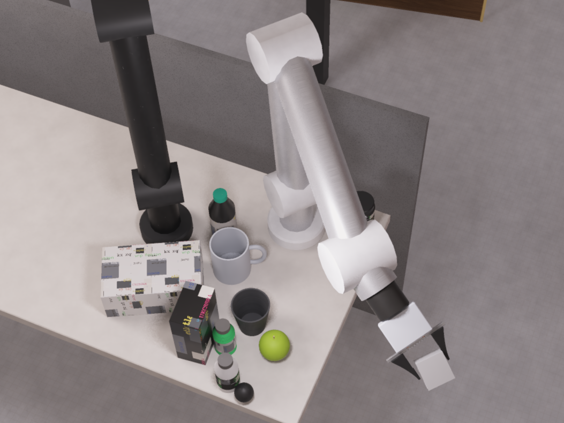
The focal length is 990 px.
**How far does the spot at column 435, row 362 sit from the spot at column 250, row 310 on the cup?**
0.5 m

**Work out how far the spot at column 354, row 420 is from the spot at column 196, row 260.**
0.99 m

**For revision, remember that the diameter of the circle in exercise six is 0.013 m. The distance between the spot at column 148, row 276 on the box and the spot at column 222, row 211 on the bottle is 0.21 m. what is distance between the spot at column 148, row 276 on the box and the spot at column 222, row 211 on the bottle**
0.21 m

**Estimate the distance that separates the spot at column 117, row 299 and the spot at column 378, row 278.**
0.62 m

